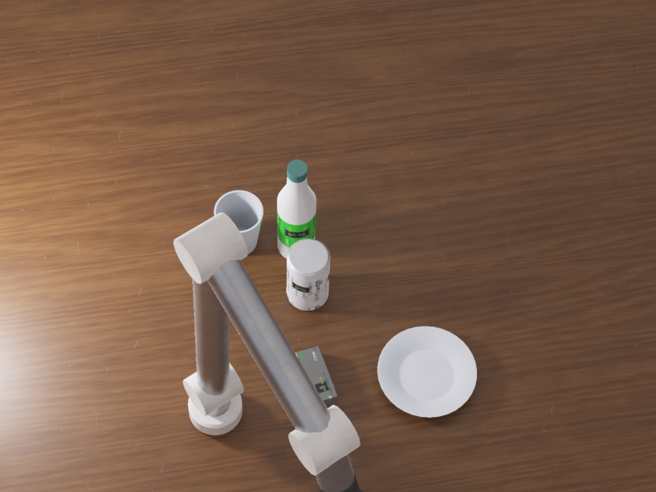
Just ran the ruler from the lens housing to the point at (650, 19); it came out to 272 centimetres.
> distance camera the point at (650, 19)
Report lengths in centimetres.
272 centimetres
